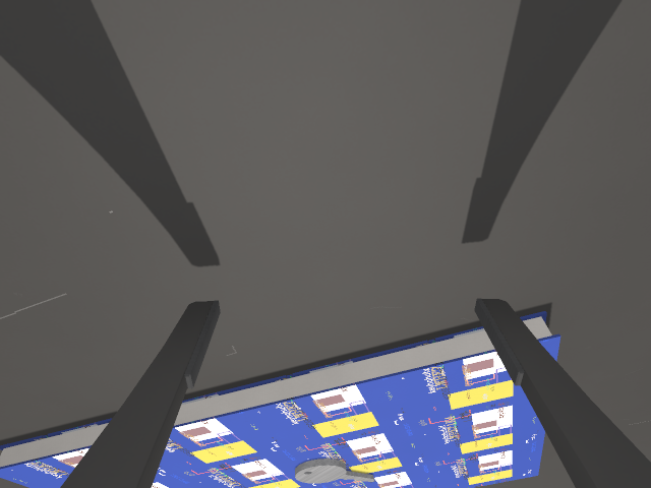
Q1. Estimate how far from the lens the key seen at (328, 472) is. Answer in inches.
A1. 8.3 inches.

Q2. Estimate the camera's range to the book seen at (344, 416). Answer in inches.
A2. 6.9 inches.

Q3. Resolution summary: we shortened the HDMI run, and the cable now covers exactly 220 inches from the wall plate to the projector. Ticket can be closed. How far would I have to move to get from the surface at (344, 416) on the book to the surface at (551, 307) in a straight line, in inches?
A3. 3.7 inches.

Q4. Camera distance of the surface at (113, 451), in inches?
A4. 2.9 inches.

